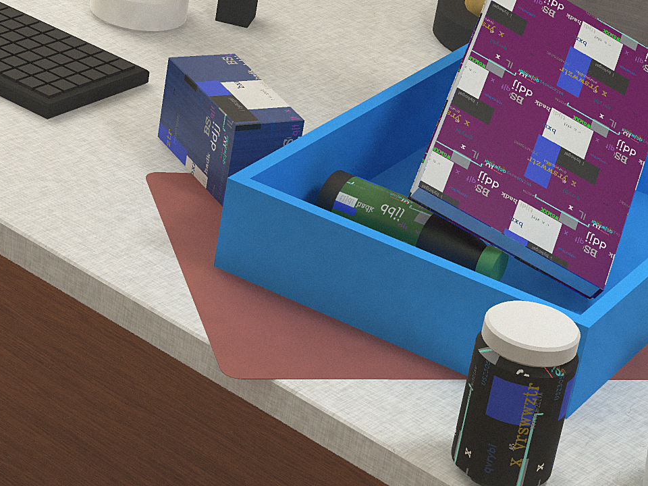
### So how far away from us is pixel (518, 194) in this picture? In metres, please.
1.7

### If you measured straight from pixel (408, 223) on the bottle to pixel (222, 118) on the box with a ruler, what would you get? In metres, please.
0.18

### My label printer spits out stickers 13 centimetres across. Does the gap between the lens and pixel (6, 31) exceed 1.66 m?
yes

